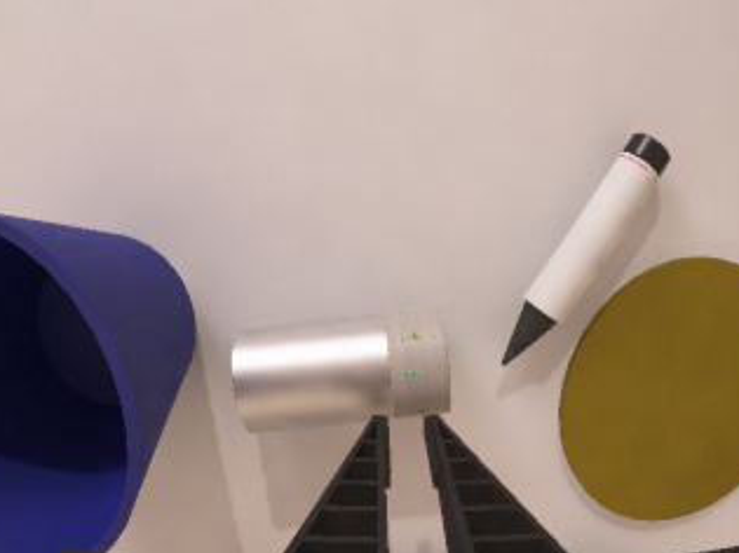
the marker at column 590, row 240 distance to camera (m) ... 0.17
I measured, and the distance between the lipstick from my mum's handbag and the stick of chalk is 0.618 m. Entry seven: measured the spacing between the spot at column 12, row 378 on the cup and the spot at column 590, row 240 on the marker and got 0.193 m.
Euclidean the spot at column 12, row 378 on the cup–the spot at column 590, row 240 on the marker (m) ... 0.193
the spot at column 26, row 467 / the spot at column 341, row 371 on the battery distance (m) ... 0.102
